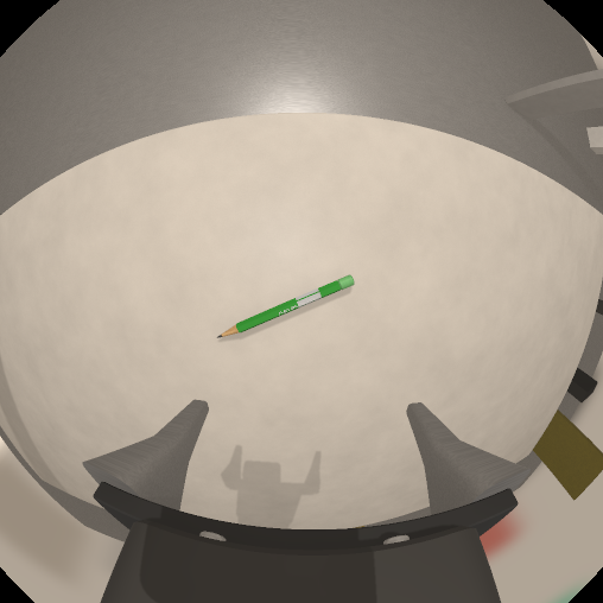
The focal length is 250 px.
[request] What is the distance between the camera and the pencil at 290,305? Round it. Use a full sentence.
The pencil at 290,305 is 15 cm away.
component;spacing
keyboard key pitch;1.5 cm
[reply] Seen from the camera, the pencil at 290,305 lies at a depth of 15 cm.
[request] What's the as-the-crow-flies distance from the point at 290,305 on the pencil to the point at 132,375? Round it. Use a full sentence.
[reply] The vector from the point at 290,305 on the pencil to the point at 132,375 has a length of 15 cm.
